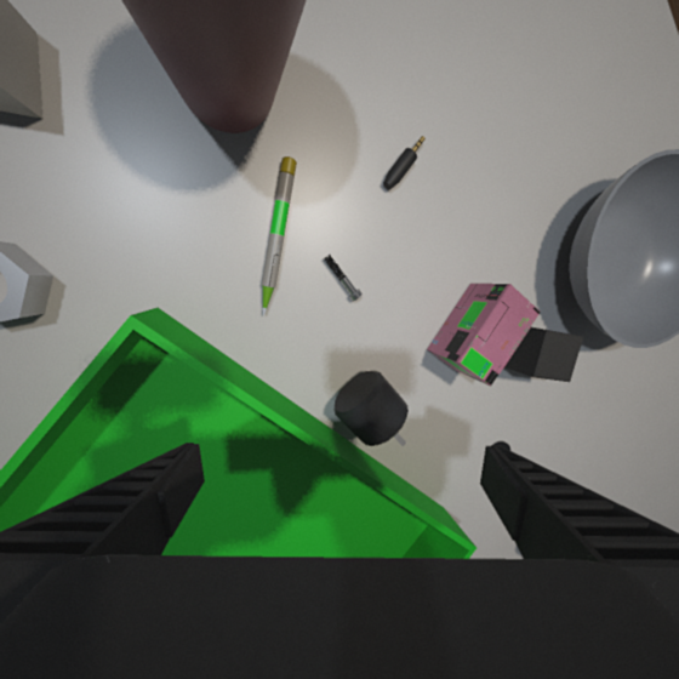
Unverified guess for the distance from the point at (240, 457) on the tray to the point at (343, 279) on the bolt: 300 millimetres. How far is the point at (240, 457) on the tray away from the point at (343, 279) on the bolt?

143 millimetres

